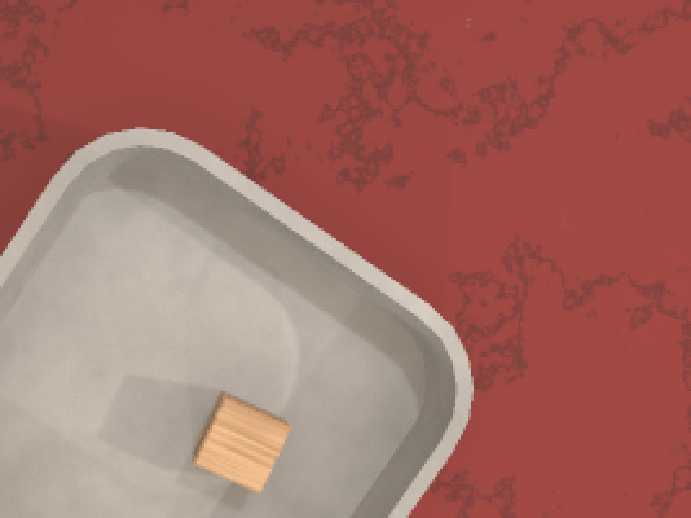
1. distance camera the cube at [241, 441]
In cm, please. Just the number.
37.7
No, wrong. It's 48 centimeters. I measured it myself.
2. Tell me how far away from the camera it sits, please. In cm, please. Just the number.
48
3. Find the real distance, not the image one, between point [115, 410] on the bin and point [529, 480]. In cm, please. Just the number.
26.3
